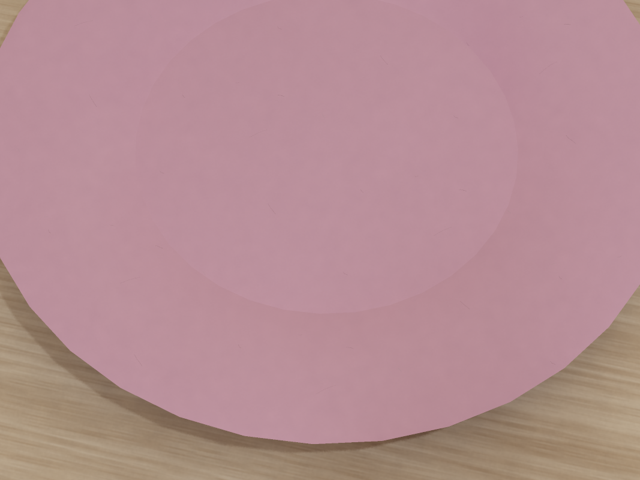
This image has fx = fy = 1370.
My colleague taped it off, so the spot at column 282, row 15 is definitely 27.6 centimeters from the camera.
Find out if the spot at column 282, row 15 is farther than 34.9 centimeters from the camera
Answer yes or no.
No
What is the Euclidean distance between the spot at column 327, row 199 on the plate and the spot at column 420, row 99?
The distance from the spot at column 327, row 199 on the plate to the spot at column 420, row 99 is 2.9 centimeters.
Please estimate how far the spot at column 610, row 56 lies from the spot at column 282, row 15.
The distance from the spot at column 610, row 56 to the spot at column 282, row 15 is 6.5 centimeters.
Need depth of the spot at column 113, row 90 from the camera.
The distance from the camera to the spot at column 113, row 90 is 26.3 centimeters.
